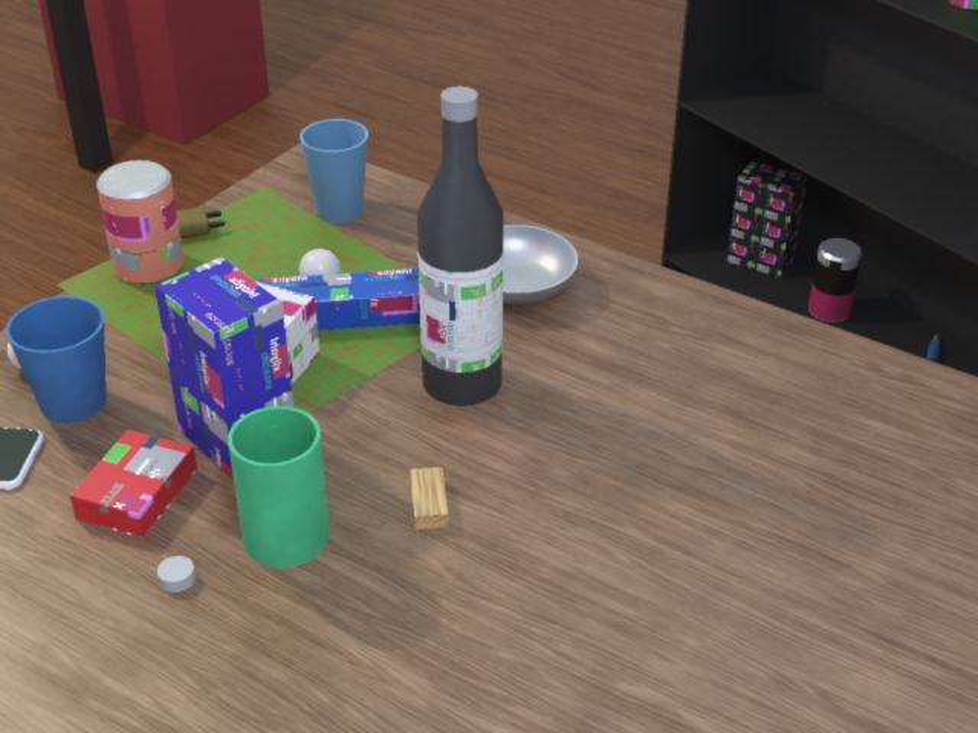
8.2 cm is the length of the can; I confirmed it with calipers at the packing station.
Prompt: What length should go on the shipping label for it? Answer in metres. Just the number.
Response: 0.082

